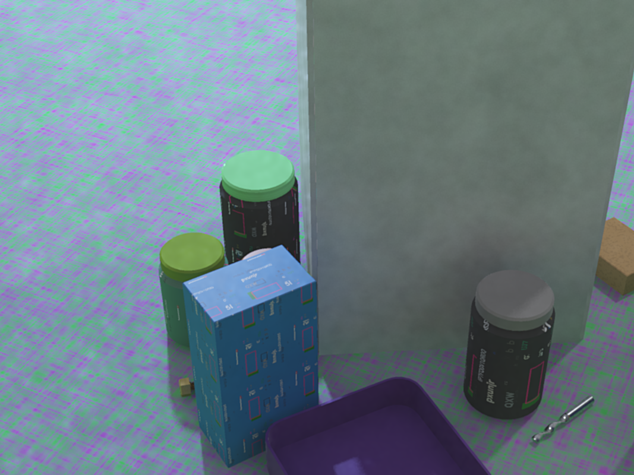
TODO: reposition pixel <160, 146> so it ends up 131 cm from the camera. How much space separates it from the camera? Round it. 138 cm.
